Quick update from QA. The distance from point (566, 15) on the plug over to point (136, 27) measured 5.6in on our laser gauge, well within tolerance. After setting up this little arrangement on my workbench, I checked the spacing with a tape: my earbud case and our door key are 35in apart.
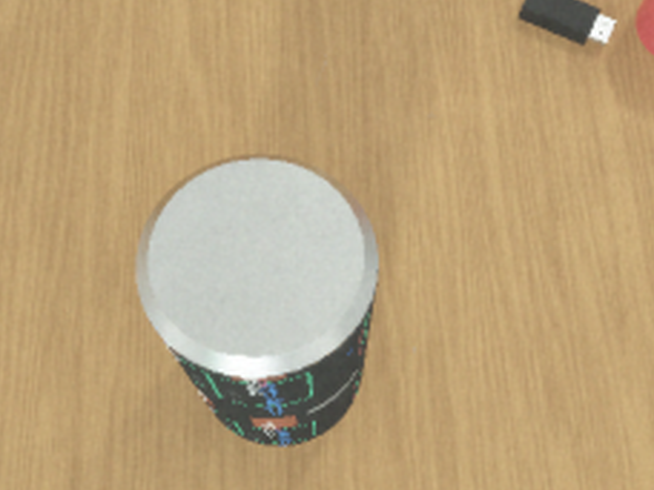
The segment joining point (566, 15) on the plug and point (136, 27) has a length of 5.6in.
